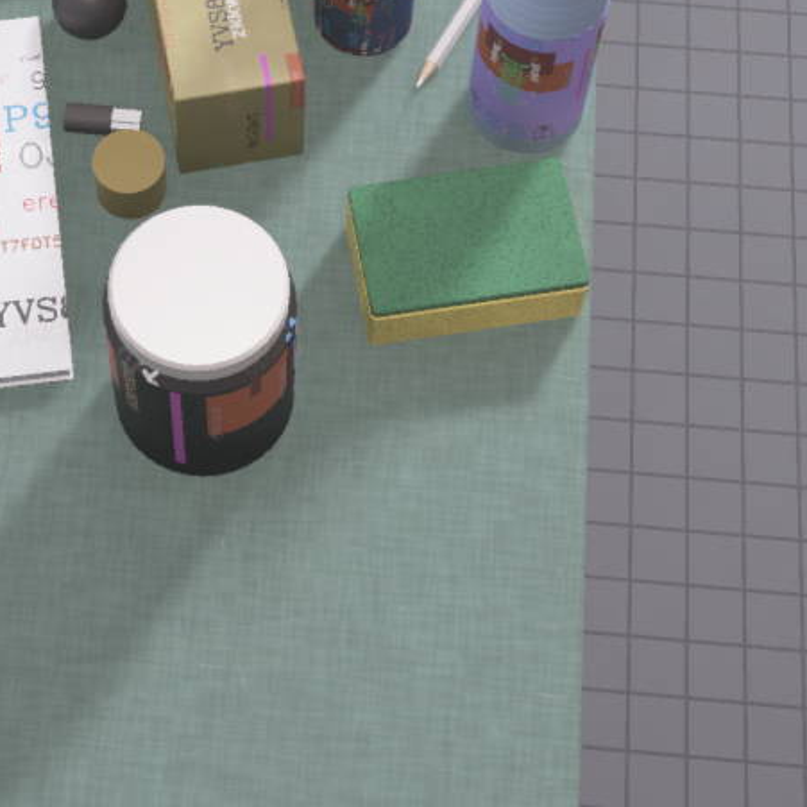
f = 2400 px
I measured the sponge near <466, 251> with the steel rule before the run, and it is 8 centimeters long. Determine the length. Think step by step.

Physical size = 8.0 cm (your figure)
There's nothing to calculate: the length is 8.0 cm.
